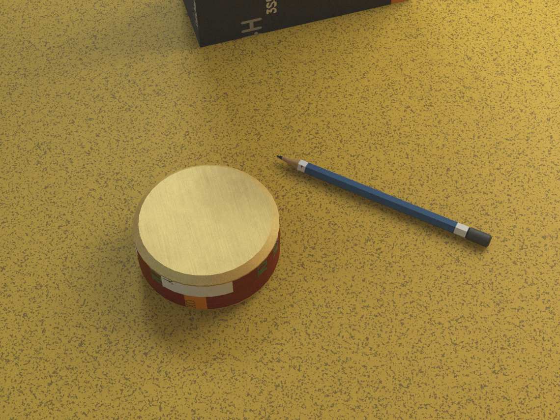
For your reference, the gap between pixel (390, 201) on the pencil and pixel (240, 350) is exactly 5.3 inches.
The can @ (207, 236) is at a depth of 22.2 inches.
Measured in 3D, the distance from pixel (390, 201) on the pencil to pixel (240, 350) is 5.3 inches.
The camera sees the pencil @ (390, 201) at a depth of 24.1 inches.
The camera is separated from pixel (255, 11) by 27.1 inches.
